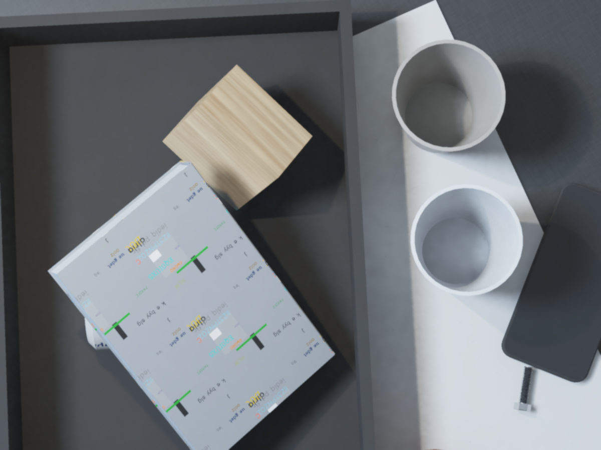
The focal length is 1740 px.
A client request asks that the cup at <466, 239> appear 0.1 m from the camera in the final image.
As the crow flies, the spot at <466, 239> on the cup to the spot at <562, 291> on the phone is 0.09 m.
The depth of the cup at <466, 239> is 1.47 m.
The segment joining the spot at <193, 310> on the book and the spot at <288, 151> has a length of 0.15 m.
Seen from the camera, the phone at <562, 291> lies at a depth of 1.46 m.
